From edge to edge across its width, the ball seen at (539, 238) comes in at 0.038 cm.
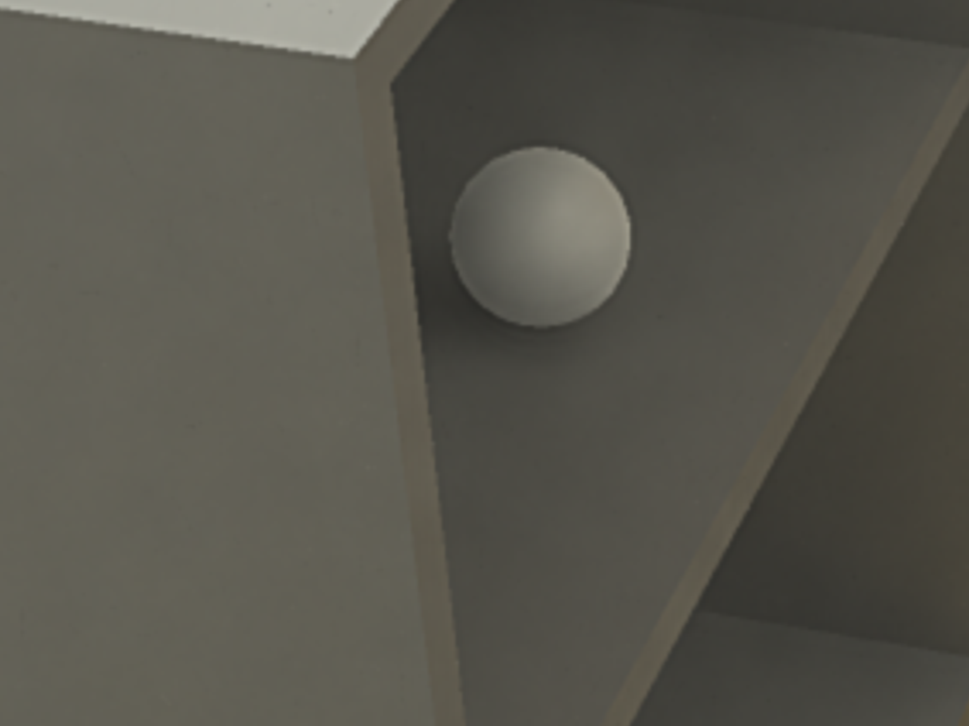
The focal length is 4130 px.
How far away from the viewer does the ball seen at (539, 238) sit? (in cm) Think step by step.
0.038 cm can't be right, so I'll go by the picture.
Actual span: about 3.8 cm
Edge pixels: (453, 236), (628, 236)
Span in pixels = 628 - 453 = 175 px
Distance from the camera = focal length * actual span / span in pixels = 4130 * 3.8 / 175 = 89.7 cm
